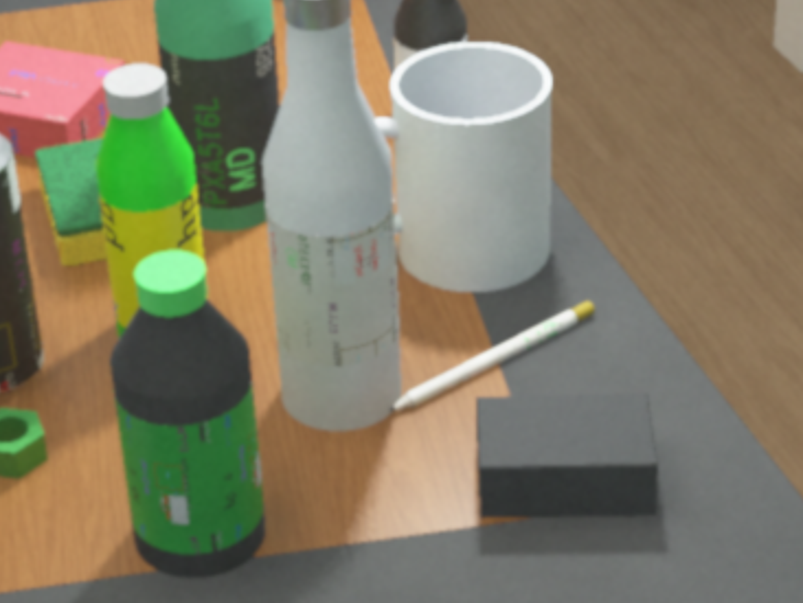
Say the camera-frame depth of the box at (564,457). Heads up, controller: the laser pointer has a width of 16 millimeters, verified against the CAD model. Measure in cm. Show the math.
Physical size ≈ 7.9 cm
Opposite edges: (479, 457), (654, 454)
Size in the image = sqrt((654 - 479)^2 + (457 - 454)^2) = 175 px
Focal length ≈ 2200 px
Distance = focal length * physical size / size in the image = 2200 * 7.9 / 175 = 99.3 cm
